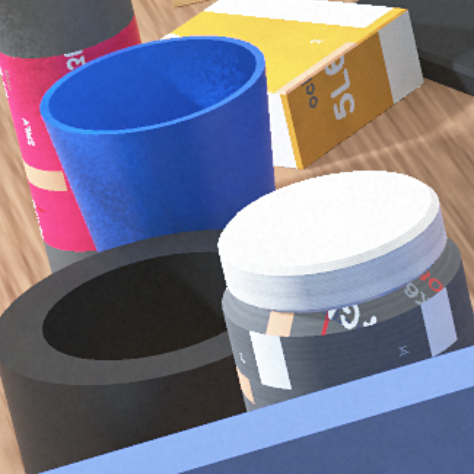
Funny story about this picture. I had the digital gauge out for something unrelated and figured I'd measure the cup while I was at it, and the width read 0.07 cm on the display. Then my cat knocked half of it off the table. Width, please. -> 0.07 cm can't be right. It looks like about 0.07 m.
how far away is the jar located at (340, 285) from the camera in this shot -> Roughly 1.49 m.
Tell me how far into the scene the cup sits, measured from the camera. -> Roughly 1.75 m.
